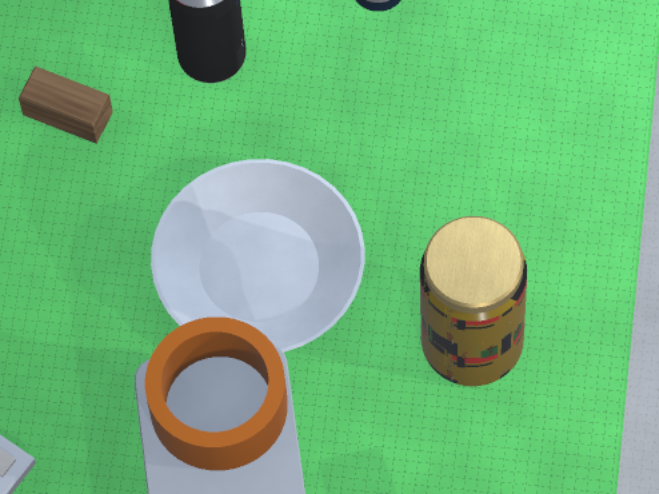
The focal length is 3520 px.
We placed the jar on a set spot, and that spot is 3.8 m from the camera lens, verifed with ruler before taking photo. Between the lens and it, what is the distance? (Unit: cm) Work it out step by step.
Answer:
Depth = 380.0 cm (as stated)
Answer: 380.0 cm
